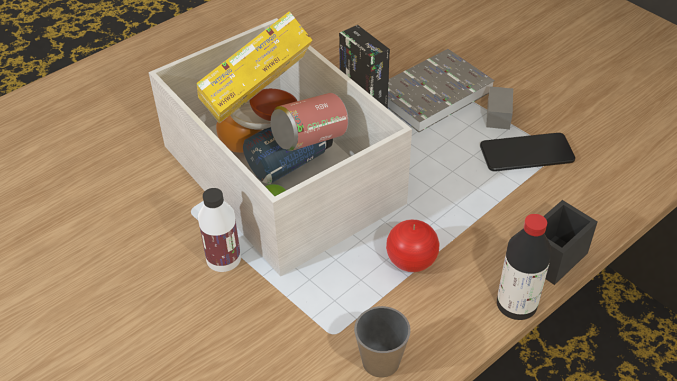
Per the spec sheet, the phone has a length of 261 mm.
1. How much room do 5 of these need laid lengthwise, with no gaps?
1305 mm
